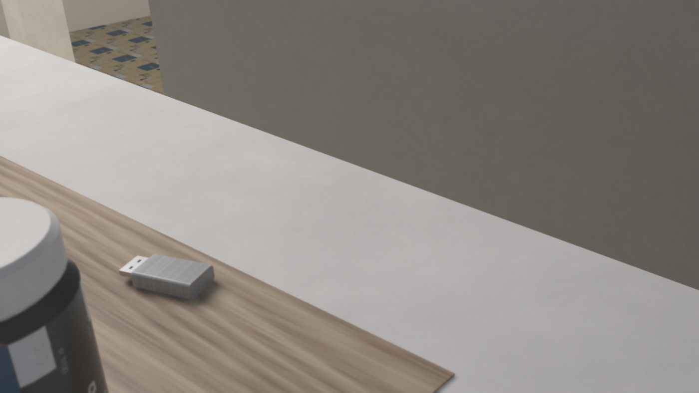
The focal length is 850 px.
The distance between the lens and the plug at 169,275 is 382 mm.
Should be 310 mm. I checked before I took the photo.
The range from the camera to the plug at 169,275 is 310 mm.
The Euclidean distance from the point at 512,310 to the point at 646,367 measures 48 mm.
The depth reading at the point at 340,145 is 710 mm.
